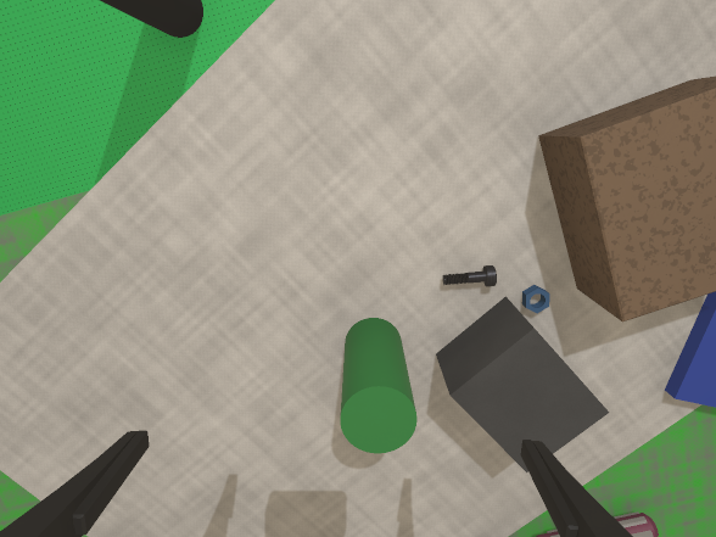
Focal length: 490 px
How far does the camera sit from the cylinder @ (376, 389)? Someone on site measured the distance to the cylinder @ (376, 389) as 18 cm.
18 cm
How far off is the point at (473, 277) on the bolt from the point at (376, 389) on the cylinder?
8.1 cm
